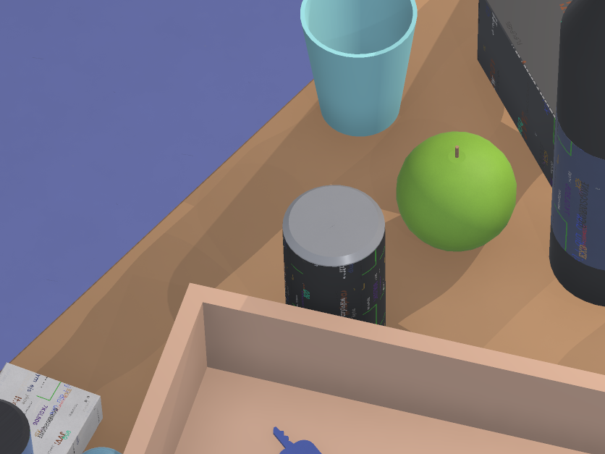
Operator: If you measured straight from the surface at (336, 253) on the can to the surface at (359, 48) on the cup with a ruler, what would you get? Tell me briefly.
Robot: ~0.9 feet
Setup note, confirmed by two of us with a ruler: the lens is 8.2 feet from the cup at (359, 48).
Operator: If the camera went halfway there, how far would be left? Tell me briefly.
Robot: That comes to 4.1 feet.
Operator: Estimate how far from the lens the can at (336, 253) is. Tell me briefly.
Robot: 7.5 feet from the camera.
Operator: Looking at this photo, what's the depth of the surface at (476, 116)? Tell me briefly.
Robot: The depth is 8.2 feet.
